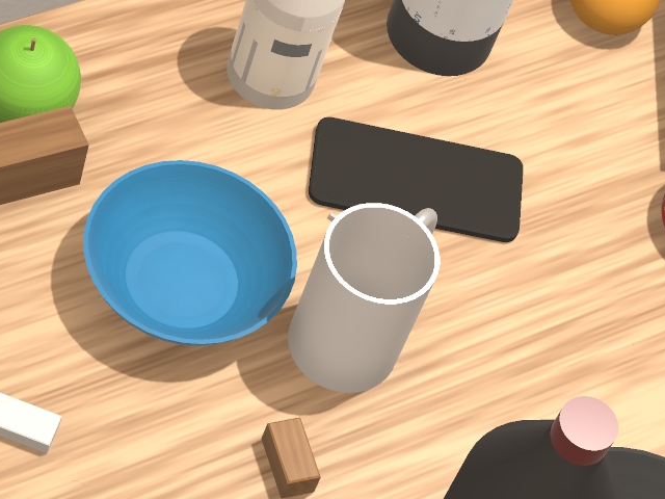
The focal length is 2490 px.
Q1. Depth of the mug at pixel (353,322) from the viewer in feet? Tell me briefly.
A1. Close to 4.9 feet.

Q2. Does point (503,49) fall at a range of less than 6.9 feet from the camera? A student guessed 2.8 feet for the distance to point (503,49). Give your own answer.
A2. yes

